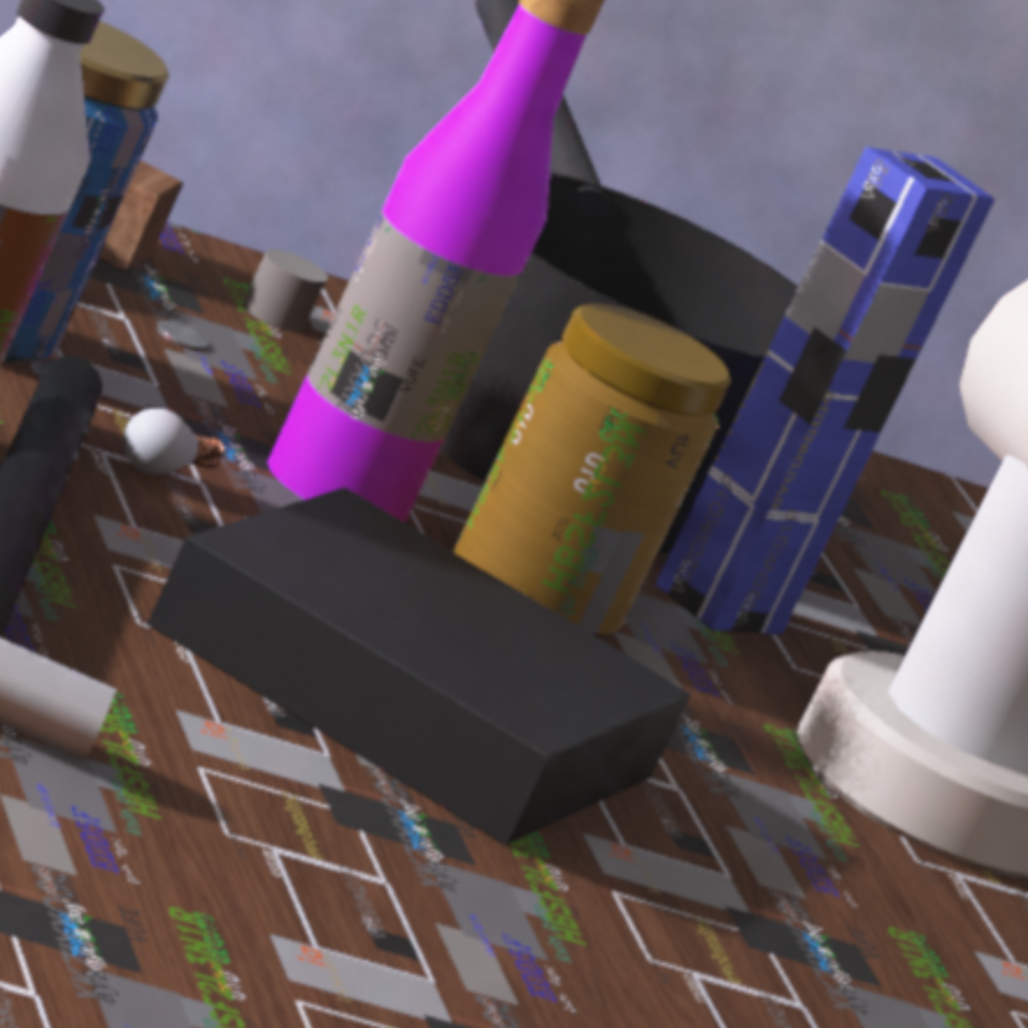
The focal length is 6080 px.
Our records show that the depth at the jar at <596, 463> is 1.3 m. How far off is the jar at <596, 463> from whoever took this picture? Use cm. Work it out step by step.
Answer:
Distance = 130.0 cm (given)
There's nothing to calculate: the depth is 130.0 cm.
